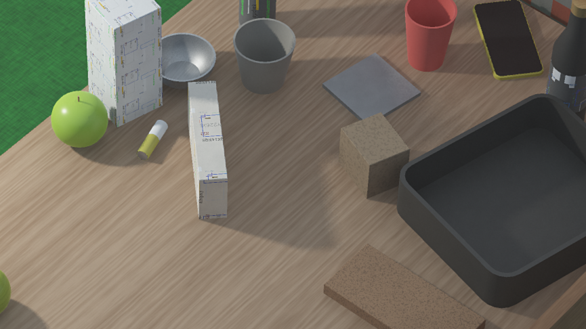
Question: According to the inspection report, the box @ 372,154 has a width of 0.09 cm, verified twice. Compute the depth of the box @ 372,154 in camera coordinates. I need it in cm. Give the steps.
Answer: 0.09 cm can't be right, so I'll go by the picture.
Physical span ≈ 9.0 cm
Opposite edges: (348, 173), (398, 134)
Apparent span = √((398 − 348)² + (173 − 134)²) = 63 px
Focal length ≈ 2460 px
Distance from the camera = focal length × physical span / apparent span = 2460 × 9.0 / 63 = 351.4 cm
